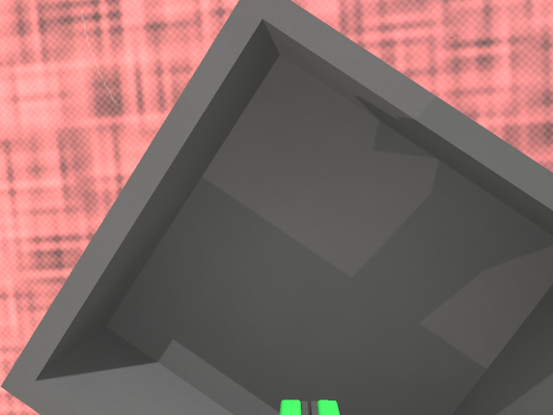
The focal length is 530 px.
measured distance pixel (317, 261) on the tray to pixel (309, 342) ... 2 cm.
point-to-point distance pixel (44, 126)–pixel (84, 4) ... 4 cm.
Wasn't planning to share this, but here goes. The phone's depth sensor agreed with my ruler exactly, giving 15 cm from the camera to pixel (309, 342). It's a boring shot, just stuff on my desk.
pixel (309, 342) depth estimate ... 15 cm.
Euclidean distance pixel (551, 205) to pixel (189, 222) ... 9 cm.
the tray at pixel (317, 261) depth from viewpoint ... 15 cm.
